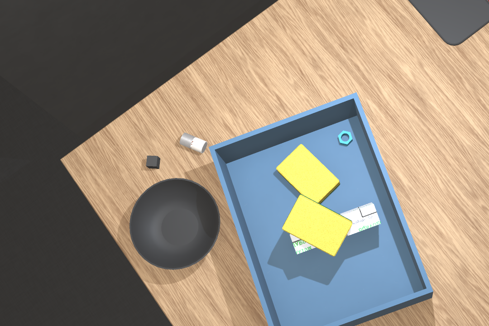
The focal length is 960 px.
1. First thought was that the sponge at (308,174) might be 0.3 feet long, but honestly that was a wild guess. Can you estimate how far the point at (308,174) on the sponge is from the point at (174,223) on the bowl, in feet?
0.9 feet
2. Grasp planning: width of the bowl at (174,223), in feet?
0.6 feet
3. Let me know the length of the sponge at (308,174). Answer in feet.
0.4 feet
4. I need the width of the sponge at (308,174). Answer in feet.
0.2 feet
